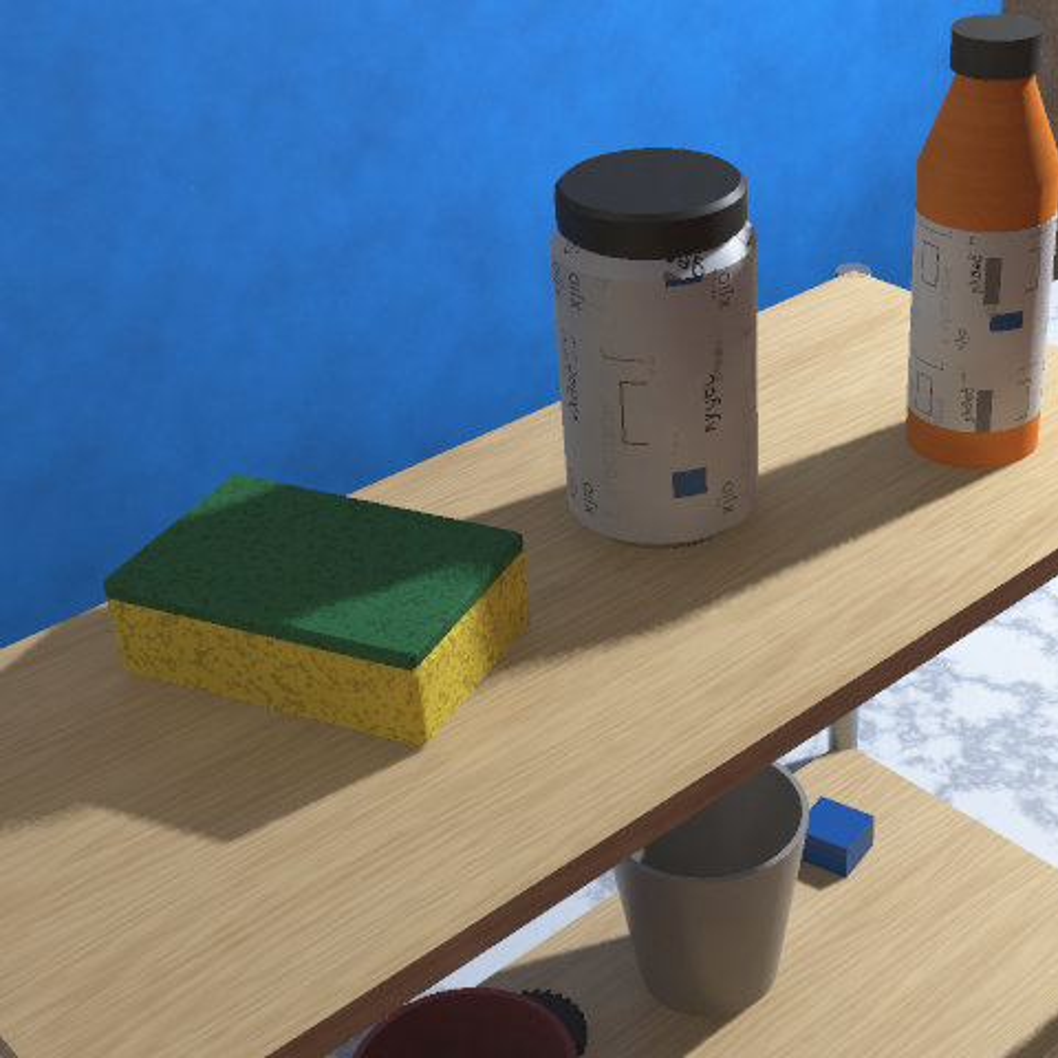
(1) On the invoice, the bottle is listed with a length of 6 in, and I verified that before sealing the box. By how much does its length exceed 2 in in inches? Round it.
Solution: 4 in
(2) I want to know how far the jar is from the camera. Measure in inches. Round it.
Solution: around 21 in
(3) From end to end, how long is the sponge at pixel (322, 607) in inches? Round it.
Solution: around 4 in
